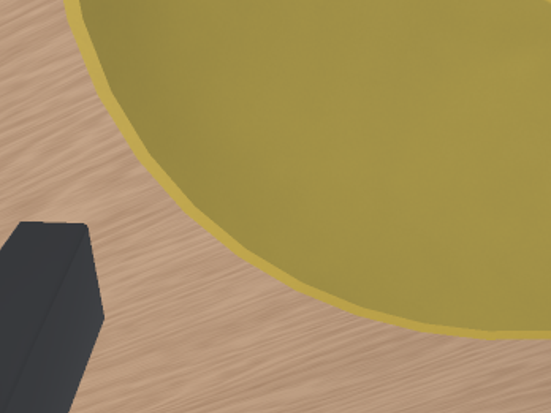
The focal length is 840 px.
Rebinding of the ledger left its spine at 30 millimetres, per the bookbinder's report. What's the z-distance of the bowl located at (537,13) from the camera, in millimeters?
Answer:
around 202 millimetres
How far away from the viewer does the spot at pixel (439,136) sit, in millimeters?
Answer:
around 217 millimetres
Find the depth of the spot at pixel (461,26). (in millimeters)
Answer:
around 206 millimetres
